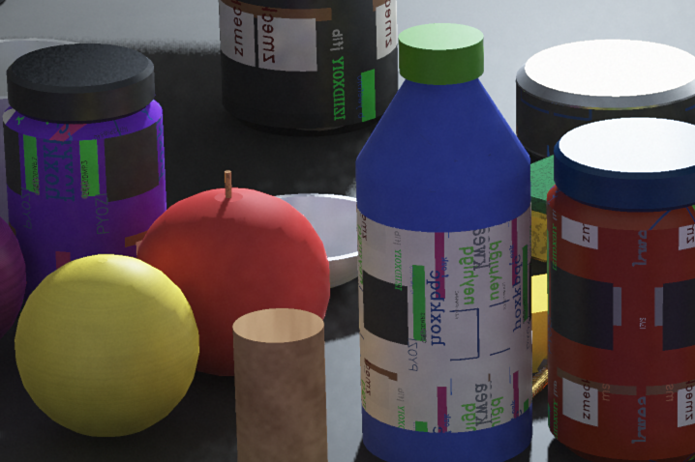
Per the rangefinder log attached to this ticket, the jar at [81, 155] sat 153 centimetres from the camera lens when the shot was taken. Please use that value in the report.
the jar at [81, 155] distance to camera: 153 centimetres
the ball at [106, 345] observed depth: 144 centimetres
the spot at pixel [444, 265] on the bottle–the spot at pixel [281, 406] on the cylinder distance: 8 centimetres
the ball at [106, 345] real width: 7 centimetres
